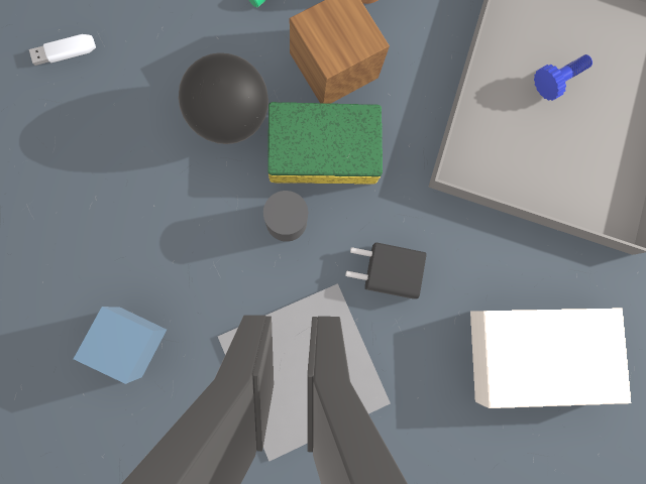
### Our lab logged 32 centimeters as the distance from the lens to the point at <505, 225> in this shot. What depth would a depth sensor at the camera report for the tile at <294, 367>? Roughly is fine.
about 30 centimeters

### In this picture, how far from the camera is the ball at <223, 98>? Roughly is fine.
about 27 centimeters

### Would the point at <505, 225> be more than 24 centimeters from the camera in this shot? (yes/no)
yes

